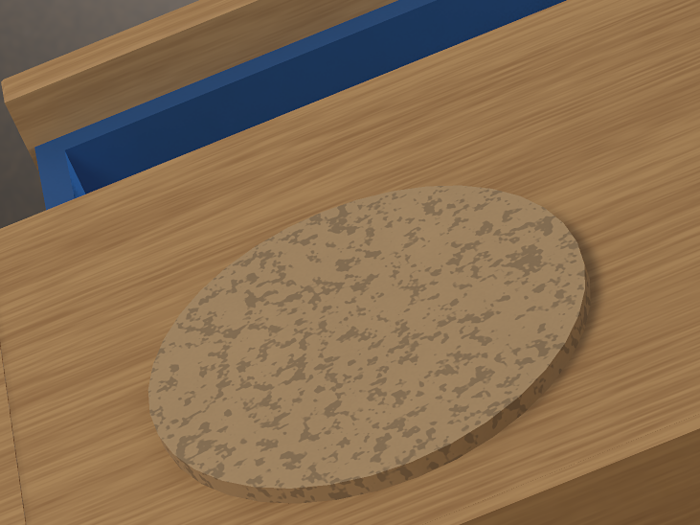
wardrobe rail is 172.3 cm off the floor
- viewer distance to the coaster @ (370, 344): 52.5 cm.
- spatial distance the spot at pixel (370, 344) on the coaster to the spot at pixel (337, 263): 3.2 cm.
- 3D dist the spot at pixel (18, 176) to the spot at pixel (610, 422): 56.6 cm.
